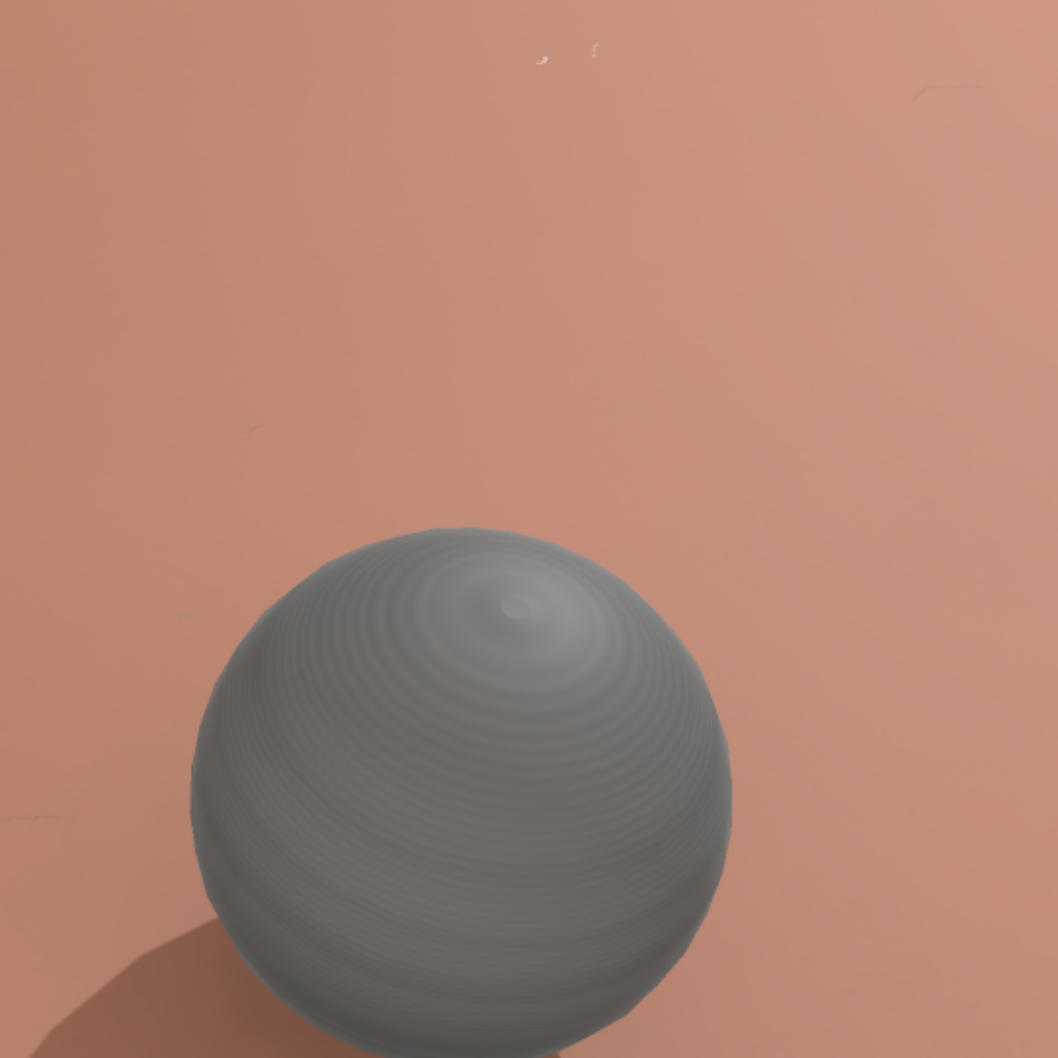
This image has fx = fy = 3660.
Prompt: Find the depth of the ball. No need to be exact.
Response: Roughly 27 centimeters.

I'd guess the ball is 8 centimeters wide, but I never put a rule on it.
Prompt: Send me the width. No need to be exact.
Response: Roughly 4 centimeters.

